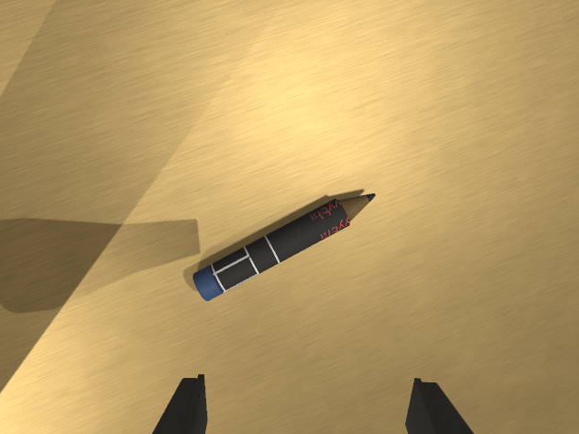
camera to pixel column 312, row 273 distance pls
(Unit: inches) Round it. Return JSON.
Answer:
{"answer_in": 10}
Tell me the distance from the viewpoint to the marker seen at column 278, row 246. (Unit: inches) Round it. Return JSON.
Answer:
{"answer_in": 8}
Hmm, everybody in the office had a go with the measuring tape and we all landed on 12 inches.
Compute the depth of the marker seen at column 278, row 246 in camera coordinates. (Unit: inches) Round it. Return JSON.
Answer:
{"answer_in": 12}
